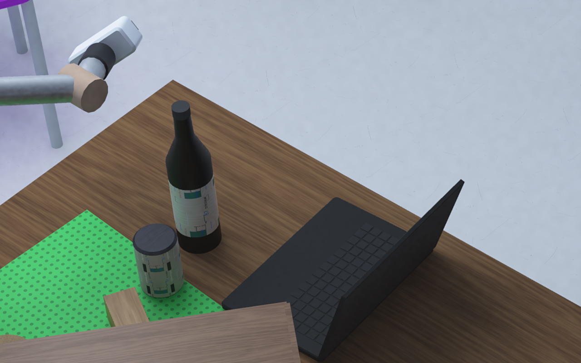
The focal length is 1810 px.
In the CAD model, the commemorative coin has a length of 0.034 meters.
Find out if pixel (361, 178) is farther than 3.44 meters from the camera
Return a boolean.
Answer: True
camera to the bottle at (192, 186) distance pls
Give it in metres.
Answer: 3 meters
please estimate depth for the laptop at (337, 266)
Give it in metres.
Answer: 3.04 meters
